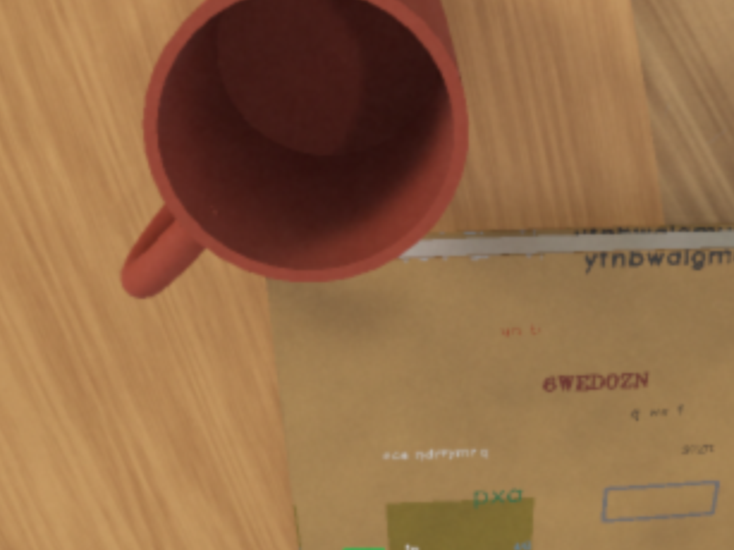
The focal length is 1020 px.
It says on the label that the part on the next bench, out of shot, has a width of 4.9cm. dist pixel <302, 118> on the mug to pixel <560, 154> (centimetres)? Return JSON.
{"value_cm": 7.5}

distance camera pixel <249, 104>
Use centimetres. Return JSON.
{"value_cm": 28.2}

